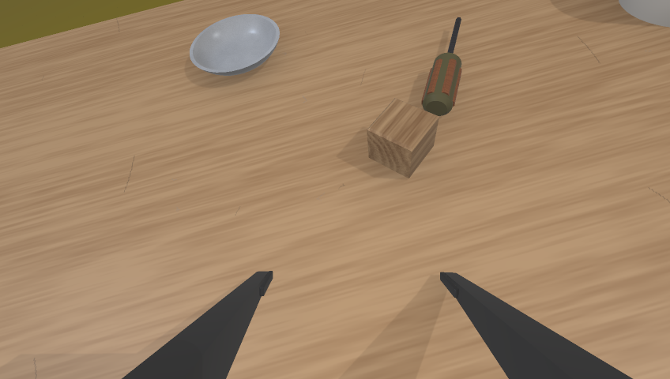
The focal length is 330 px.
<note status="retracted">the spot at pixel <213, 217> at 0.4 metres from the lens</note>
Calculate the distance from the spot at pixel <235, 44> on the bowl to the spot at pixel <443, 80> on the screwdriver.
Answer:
0.193 metres.
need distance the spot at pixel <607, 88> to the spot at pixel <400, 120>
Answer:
0.154 metres.
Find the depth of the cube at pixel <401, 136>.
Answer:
0.189 metres.
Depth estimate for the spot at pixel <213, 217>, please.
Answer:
0.213 metres.
